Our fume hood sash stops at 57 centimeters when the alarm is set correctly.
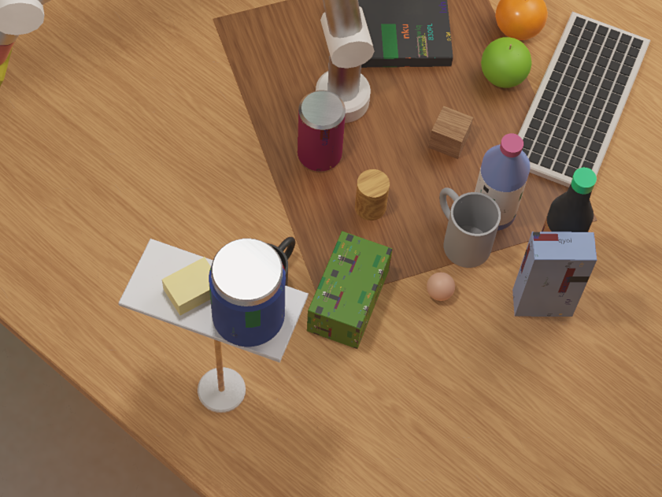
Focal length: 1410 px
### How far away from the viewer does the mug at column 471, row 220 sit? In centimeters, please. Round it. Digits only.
201

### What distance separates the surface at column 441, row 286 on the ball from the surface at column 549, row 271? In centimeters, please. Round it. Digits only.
17

